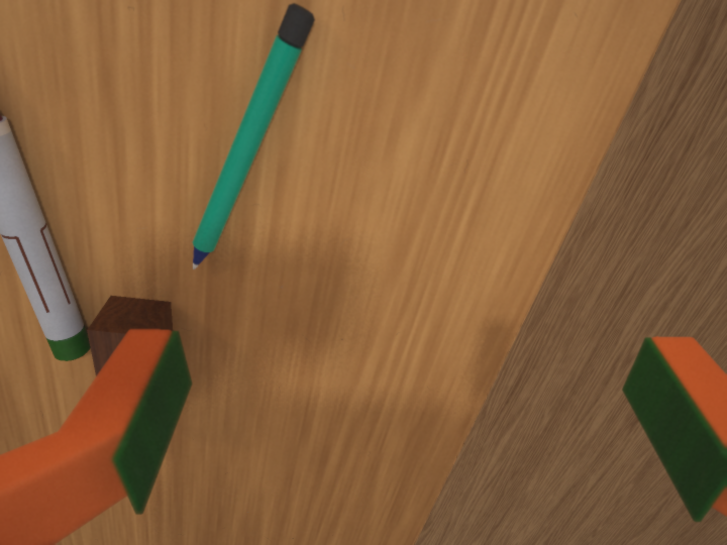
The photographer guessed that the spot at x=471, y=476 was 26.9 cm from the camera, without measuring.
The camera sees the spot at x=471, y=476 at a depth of 129.5 cm.
